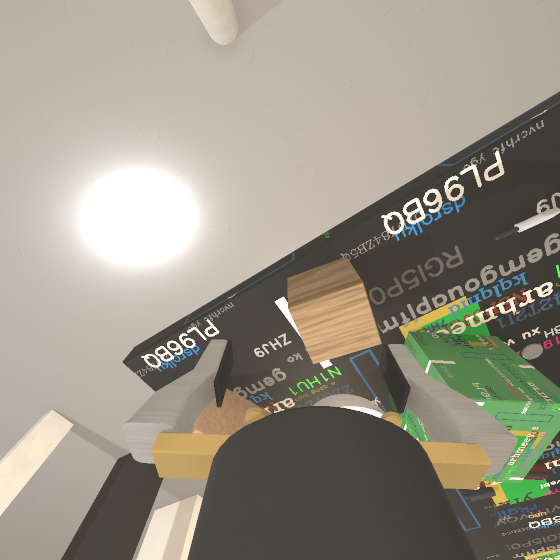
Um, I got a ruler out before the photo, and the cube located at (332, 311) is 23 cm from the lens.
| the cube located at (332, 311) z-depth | 23 cm |
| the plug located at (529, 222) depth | 25.4 cm |
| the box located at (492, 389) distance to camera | 23.9 cm |
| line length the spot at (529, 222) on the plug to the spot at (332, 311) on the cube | 21.6 cm |
